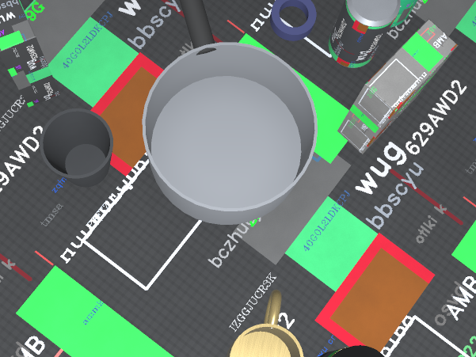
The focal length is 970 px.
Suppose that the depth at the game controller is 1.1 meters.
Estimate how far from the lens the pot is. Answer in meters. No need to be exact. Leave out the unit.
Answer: 1.04
